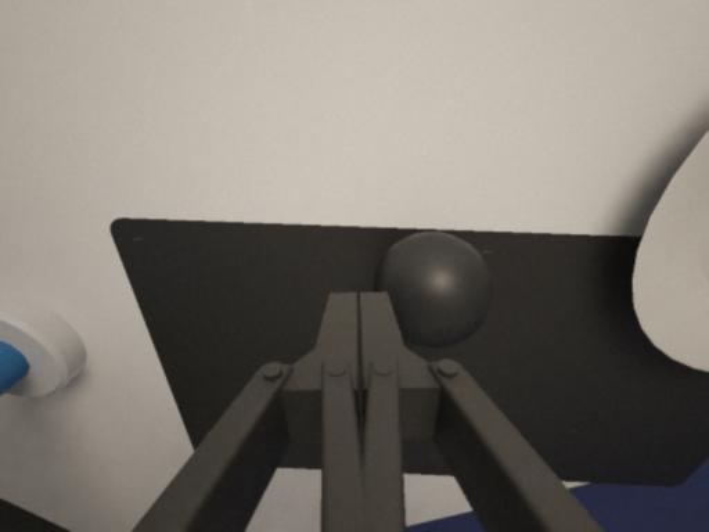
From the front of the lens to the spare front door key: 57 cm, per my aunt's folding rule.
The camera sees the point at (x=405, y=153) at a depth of 16.7 cm.
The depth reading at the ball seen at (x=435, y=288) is 13.9 cm.
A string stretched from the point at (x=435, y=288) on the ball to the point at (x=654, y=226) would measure 12.5 cm.
